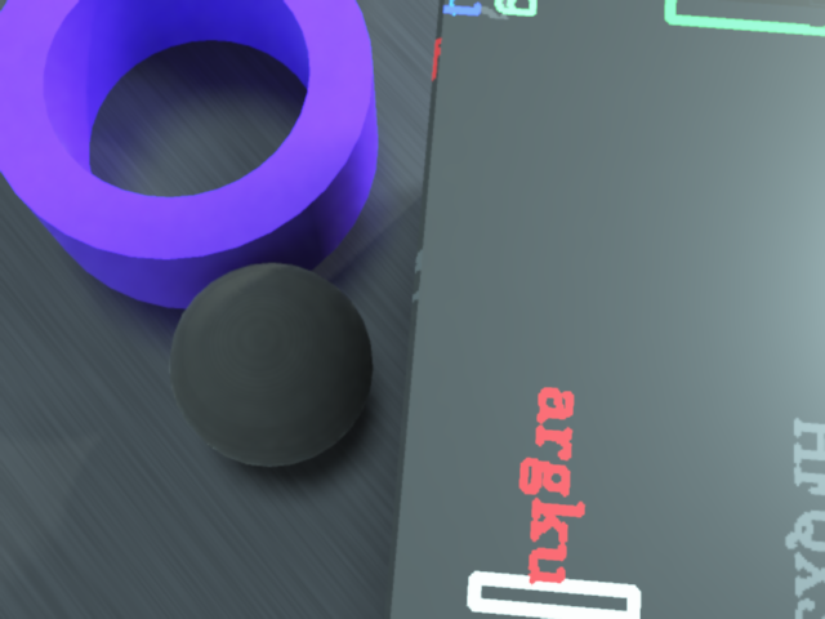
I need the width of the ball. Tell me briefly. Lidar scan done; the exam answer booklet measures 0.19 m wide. 0.054 m or so.
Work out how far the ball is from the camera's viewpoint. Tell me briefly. Close to 0.3 m.
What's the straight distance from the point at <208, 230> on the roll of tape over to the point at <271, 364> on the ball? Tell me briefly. Straight line: 0.045 m.
